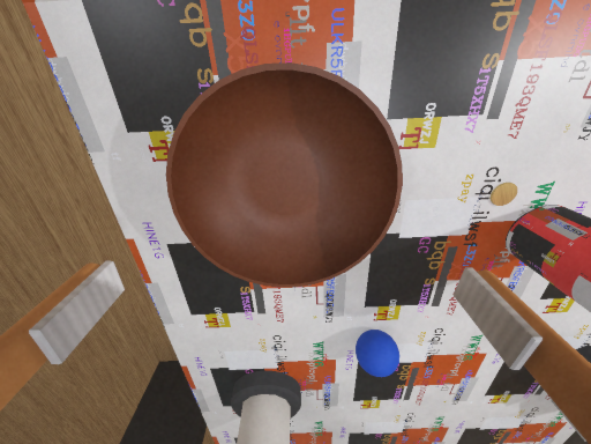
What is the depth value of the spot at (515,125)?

0.176 m.

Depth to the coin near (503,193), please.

0.198 m.

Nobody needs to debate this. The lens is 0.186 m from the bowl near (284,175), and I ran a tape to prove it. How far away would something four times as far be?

0.744 m.

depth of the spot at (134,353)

1.527 m.

